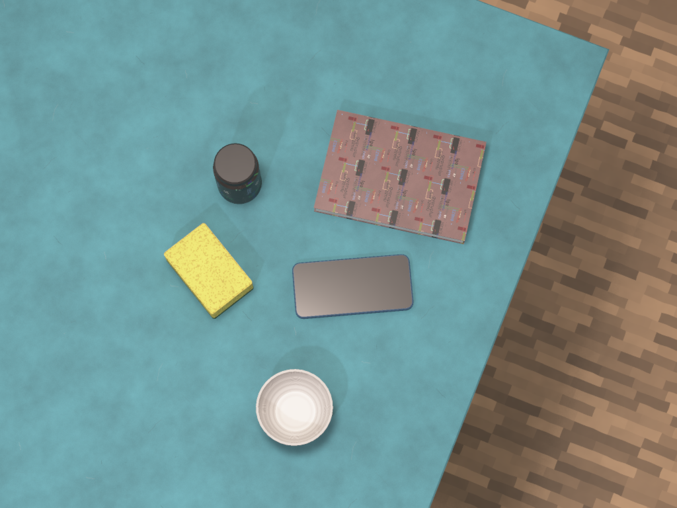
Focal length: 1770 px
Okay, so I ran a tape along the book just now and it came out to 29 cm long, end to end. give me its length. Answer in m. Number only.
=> 0.29
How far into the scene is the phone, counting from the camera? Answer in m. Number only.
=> 3.34
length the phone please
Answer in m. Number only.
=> 0.22
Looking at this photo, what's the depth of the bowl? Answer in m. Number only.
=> 3.29
